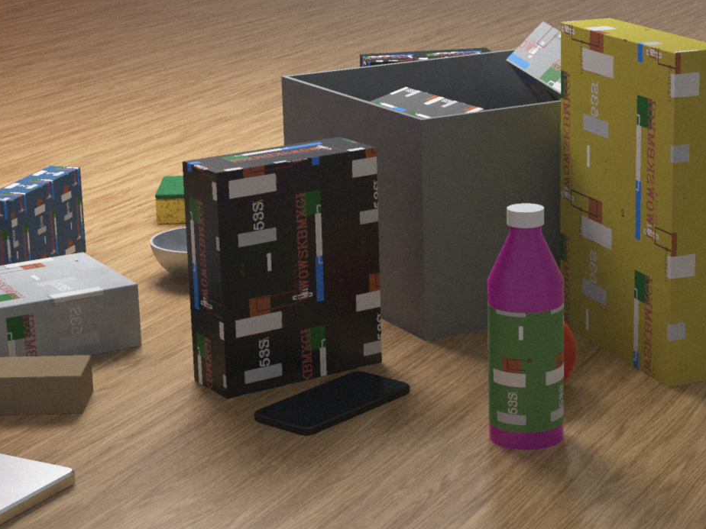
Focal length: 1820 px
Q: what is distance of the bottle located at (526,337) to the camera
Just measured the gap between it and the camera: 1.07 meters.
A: 1.07 meters.
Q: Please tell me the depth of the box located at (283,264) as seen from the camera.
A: It's 1.19 meters away.
